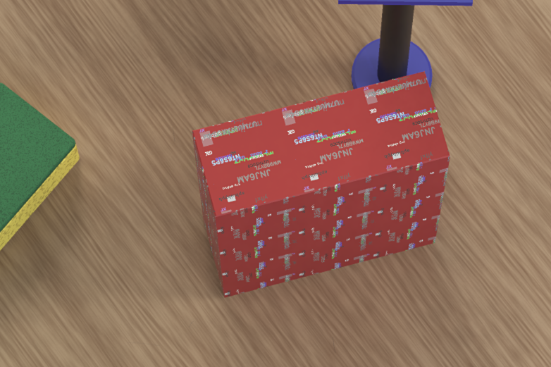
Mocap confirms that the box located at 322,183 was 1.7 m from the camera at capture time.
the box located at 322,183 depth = 1.7 m
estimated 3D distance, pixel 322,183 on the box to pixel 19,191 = 0.3 m
